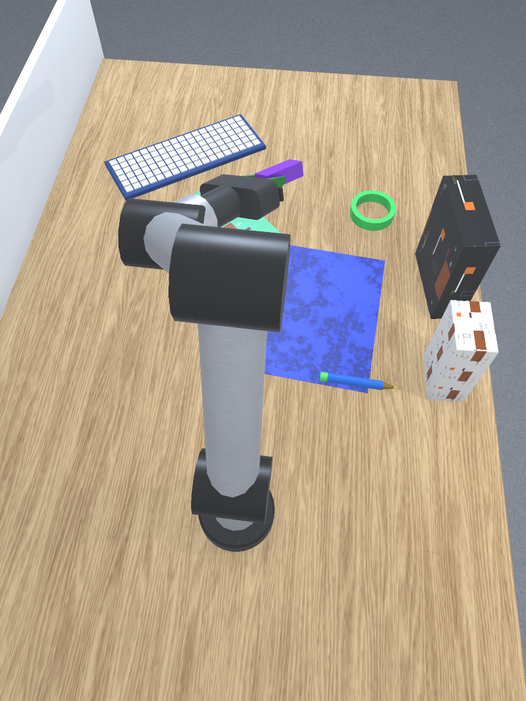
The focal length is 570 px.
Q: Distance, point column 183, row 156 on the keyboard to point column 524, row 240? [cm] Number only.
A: 145.5
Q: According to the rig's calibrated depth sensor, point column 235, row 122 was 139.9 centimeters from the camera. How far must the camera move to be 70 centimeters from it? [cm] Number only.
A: 69.9
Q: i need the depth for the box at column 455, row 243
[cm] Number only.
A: 97.9
